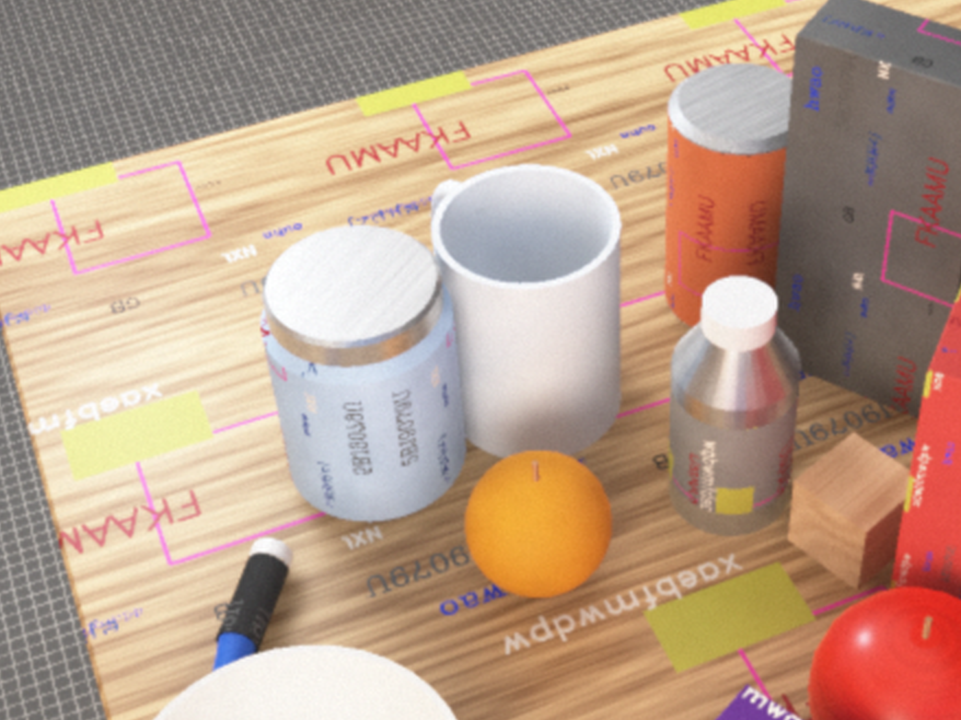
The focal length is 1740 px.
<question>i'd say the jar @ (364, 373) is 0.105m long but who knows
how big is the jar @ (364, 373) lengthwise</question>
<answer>approximately 0.128m</answer>
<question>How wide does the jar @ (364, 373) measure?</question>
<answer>approximately 0.076m</answer>
